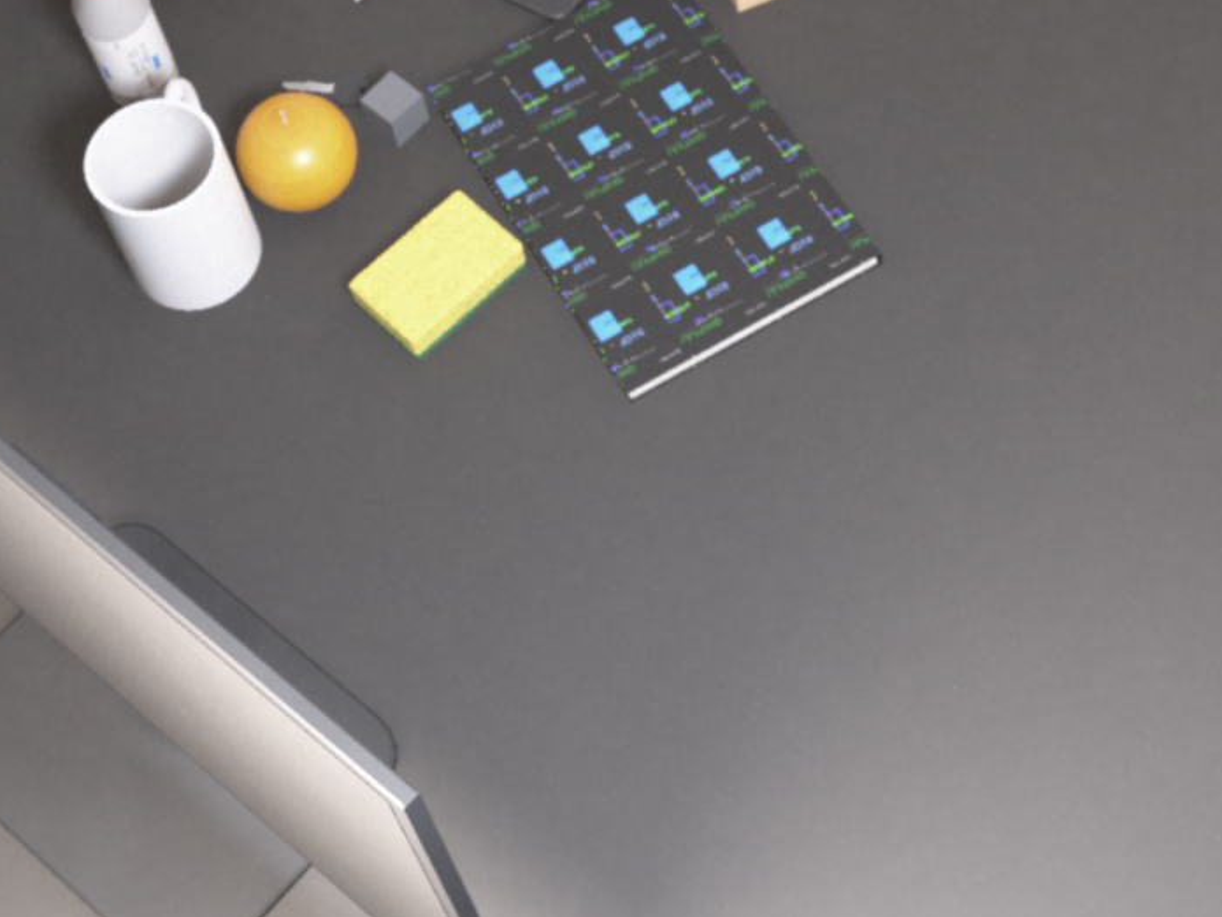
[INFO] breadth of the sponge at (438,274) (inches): 2
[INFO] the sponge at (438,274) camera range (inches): 60
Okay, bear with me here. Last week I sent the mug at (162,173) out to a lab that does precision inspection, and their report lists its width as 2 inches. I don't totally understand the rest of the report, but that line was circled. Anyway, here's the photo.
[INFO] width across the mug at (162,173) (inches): 2
